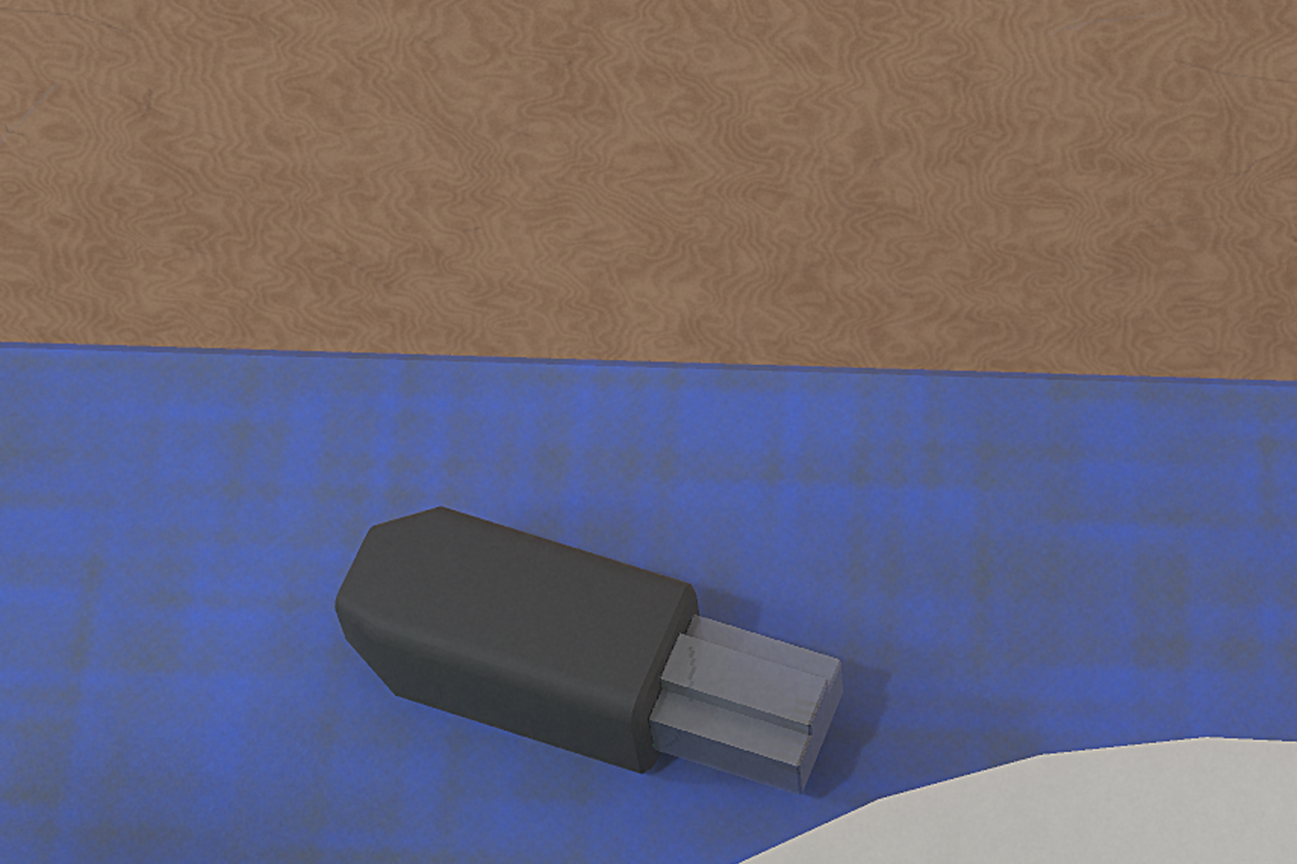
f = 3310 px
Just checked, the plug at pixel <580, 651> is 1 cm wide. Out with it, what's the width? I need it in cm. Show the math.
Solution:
True span = 1.0 cm (as stated)
No estimate is needed, so the answer is 1.0 cm.
